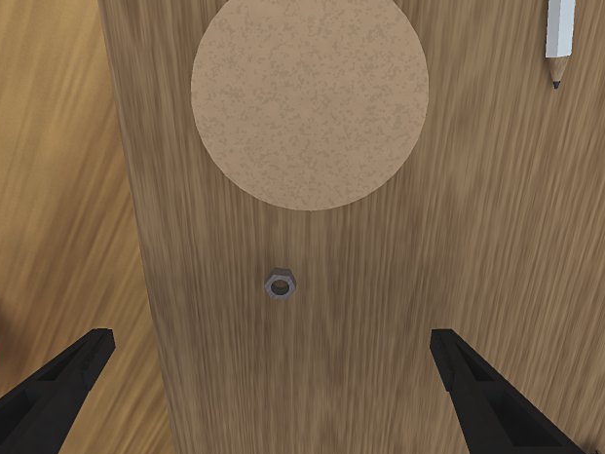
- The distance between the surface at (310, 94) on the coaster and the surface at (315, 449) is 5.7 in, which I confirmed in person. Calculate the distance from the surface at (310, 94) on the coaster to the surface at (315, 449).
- 5.7 in
